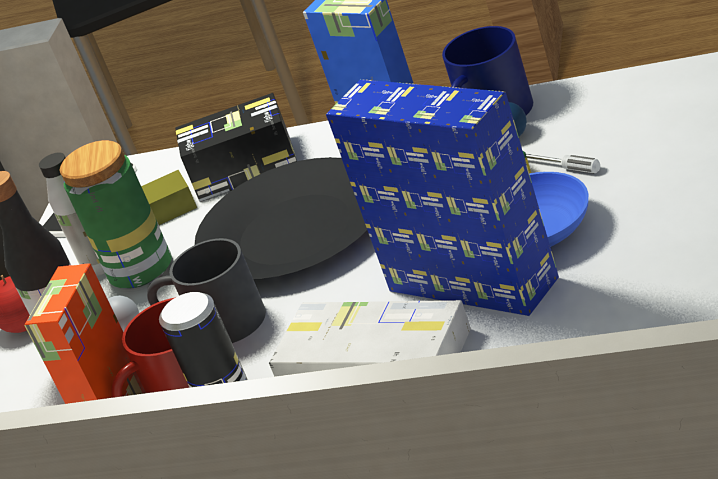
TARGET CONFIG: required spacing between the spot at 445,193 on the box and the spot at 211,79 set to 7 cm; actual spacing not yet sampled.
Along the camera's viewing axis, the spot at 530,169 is 180.6 cm out.
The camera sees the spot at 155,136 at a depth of 402.5 cm.
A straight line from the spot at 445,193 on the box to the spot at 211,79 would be 268 cm long.
